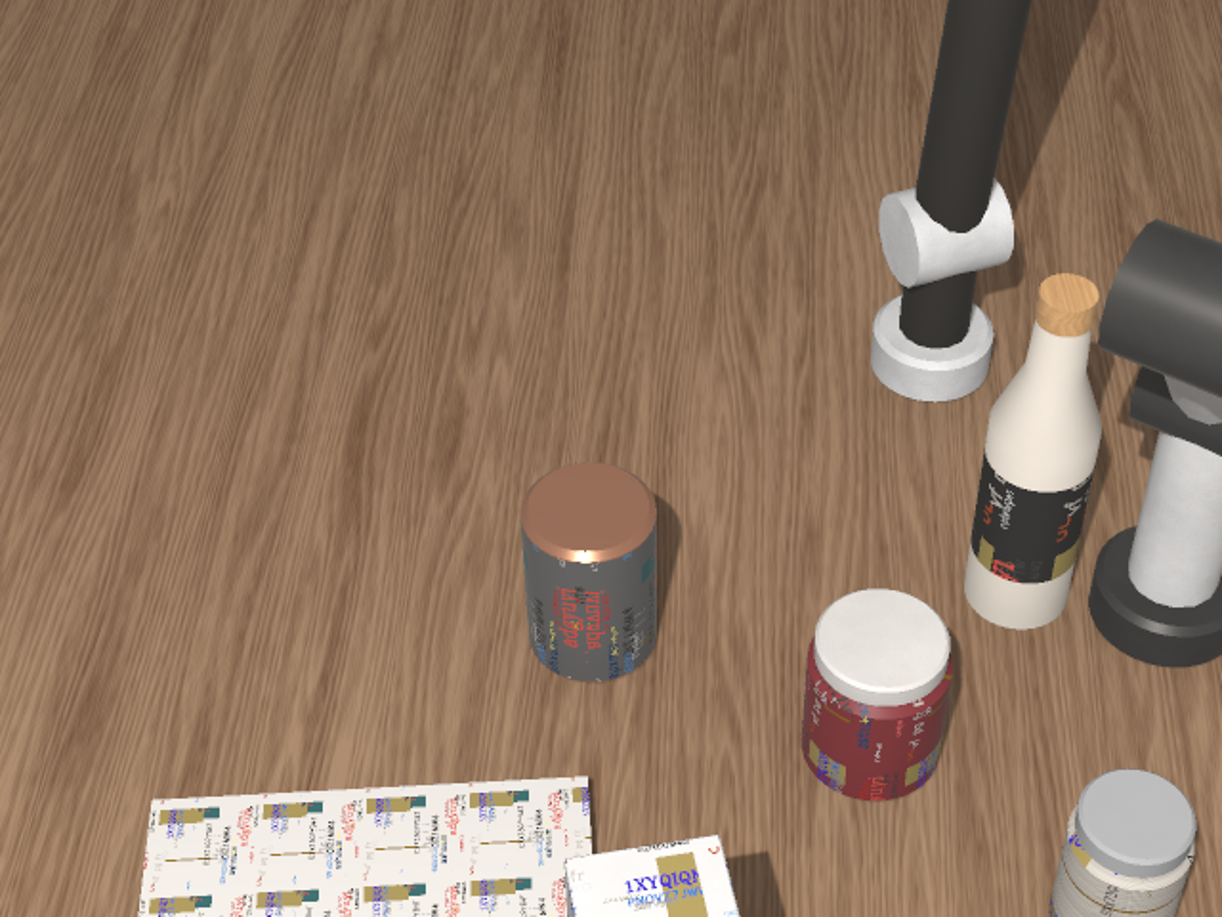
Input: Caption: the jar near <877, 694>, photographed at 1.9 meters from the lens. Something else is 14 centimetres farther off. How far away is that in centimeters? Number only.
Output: 204
